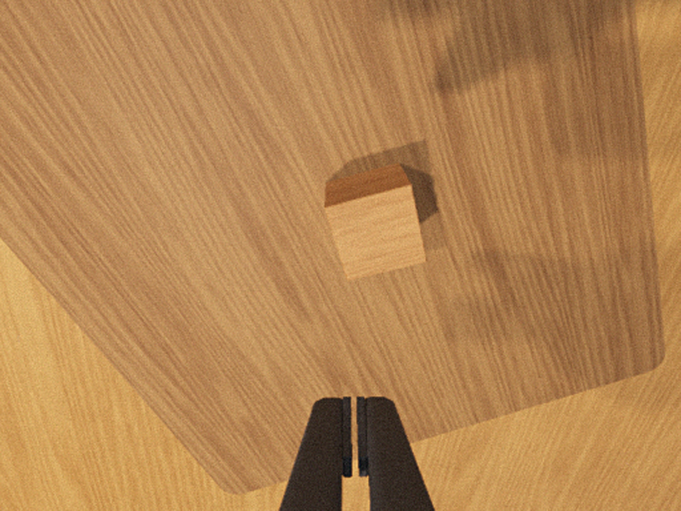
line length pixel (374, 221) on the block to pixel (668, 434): 331 millimeters
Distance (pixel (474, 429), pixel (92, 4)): 369 millimeters
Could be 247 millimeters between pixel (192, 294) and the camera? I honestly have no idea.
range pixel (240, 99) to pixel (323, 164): 55 millimeters
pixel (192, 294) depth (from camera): 269 millimeters
